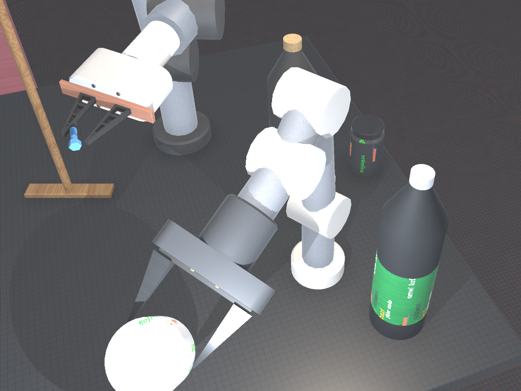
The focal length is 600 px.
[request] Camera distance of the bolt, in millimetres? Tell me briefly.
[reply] Measured from the camera, the bolt is 695 mm away.
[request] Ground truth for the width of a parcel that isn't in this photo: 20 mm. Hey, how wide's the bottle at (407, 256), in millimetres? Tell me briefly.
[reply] The bottle at (407, 256) measures 83 mm across.
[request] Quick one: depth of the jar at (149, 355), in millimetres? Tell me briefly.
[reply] The jar at (149, 355) sits 633 mm from the camera.
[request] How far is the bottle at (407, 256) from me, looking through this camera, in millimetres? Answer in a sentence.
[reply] Measured from the camera, the bottle at (407, 256) is 782 mm away.
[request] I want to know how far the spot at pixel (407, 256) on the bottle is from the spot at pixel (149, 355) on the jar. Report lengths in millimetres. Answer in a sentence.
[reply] A string stretched from the spot at pixel (407, 256) on the bottle to the spot at pixel (149, 355) on the jar would measure 340 mm.
